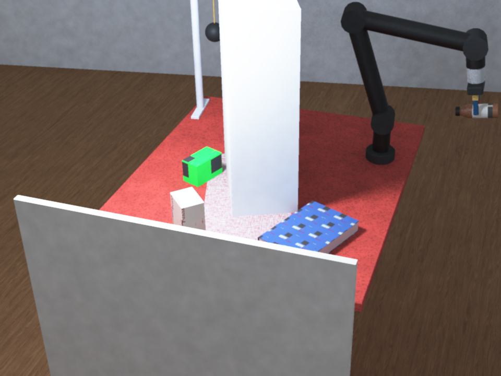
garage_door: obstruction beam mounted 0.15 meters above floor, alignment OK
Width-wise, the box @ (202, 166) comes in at 0.1 meters.
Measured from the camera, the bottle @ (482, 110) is 2.5 meters away.
